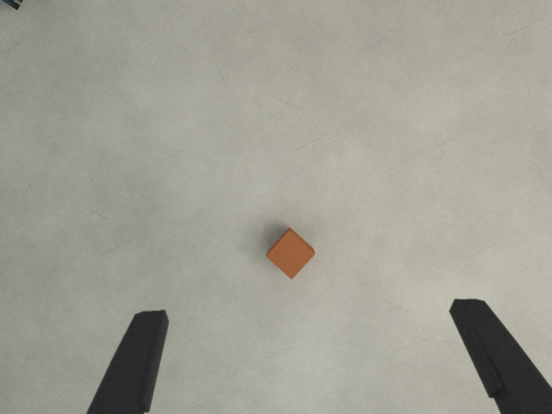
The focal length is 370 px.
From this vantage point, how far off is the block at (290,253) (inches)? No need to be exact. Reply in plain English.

Somewhere near 9 in.

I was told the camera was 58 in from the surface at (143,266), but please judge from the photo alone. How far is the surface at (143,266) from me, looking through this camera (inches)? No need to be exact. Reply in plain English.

About 10 in from the camera.

